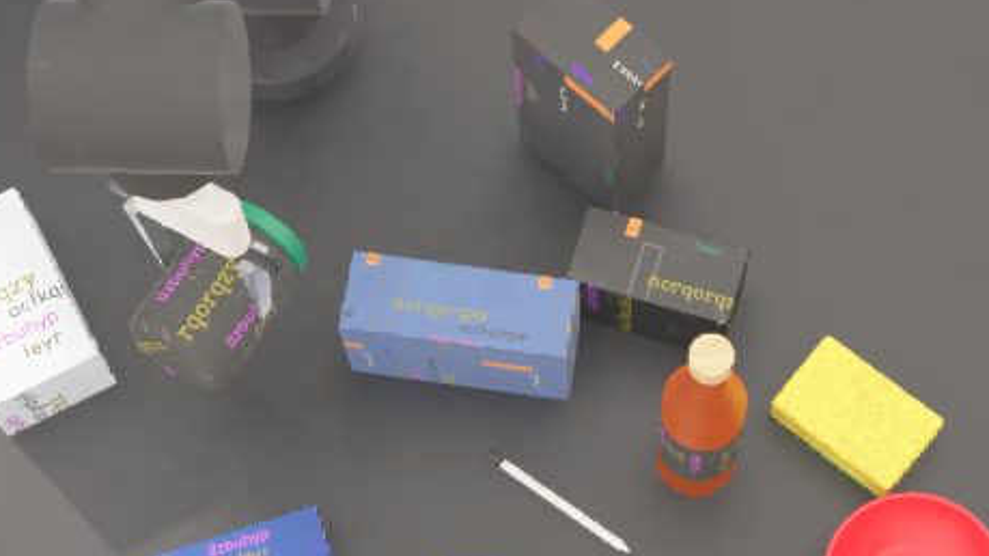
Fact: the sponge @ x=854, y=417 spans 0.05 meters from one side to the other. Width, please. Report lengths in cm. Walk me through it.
Actual size = 5.0 cm (from the question)
So the width is 5.0 cm.
